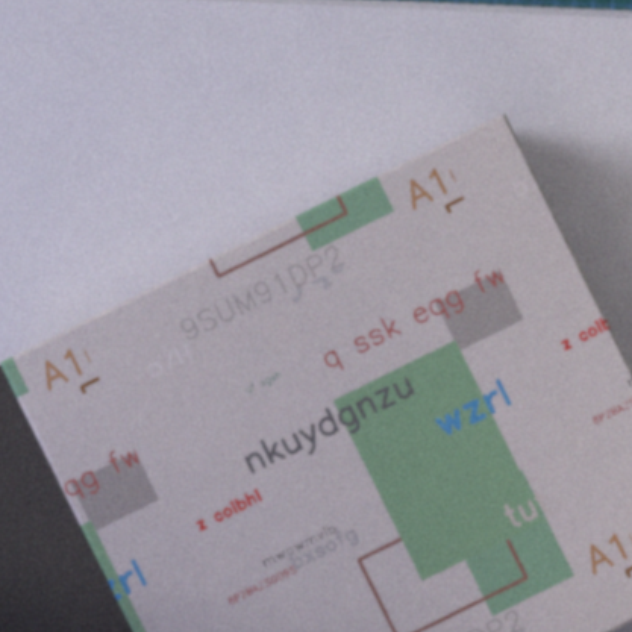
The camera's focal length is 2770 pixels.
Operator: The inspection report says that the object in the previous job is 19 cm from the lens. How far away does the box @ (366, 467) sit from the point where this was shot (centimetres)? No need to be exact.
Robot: ~61 cm.
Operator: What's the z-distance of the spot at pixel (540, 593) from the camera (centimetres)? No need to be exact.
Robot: ~61 cm.
